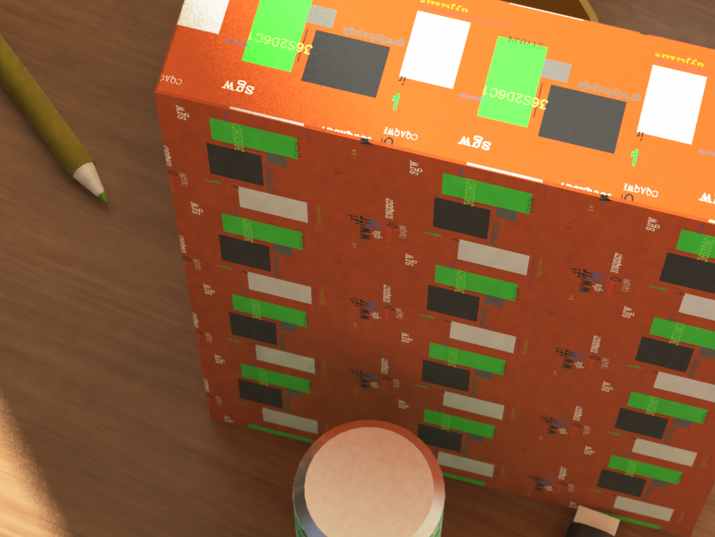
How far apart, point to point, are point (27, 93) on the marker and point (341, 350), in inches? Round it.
9 inches

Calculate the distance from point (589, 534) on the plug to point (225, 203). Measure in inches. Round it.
10 inches

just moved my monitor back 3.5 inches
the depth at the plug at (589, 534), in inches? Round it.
39 inches

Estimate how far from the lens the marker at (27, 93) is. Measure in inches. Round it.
41 inches

